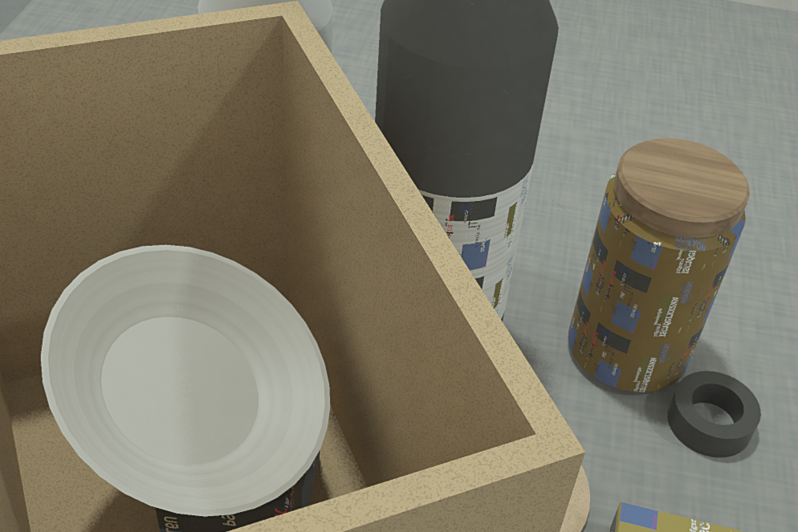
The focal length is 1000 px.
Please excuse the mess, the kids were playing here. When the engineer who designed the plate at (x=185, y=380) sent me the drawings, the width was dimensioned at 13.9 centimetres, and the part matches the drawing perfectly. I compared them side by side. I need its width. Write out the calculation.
Actual span = 13.9 cm (given)
No estimate is needed, so the answer is 13.9 cm.
